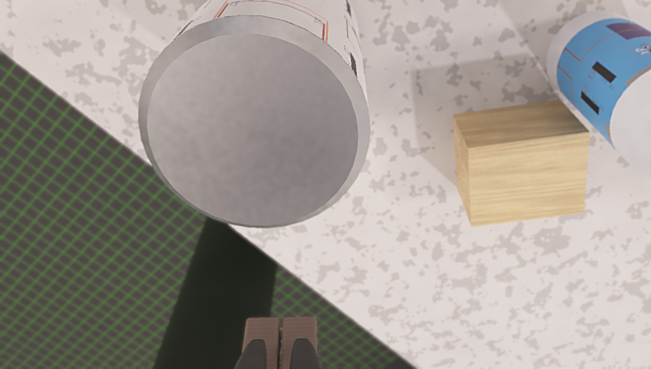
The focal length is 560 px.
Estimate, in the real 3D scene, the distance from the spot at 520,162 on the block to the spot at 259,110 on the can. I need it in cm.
about 14.1 cm

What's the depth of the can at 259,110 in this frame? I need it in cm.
about 17.1 cm

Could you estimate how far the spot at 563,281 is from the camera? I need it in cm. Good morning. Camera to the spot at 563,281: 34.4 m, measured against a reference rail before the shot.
I think there's been a mix-up: it looks like 34.4 cm, not 34.4 m.

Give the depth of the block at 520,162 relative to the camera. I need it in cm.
about 25.9 cm

